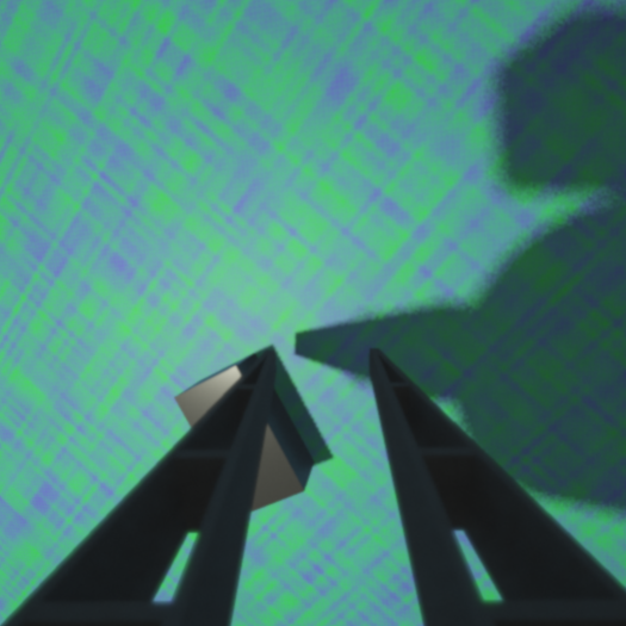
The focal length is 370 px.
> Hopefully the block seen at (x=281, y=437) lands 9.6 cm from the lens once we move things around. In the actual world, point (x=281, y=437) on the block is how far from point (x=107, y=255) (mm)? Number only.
94
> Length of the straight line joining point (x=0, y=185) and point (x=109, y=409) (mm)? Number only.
97
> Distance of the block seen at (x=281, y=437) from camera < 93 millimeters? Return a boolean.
False
